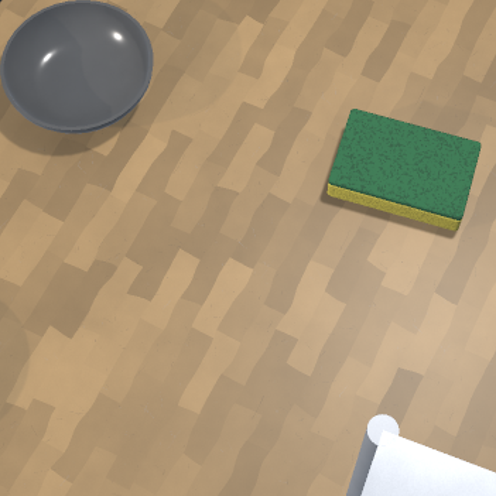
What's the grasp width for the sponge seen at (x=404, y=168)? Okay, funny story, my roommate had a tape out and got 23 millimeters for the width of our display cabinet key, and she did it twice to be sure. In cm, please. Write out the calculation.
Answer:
Depth ≈ 93.4 cm
Edge pixels: (392, 212), (415, 125)
Span in the image = √((415 − 392)² + (212 − 125)²) = 90 px
Focal length ≈ 1140 px
Physical span = depth × span in the image / focal length = 93.4 × 90 / 1140 = 7.4 cm
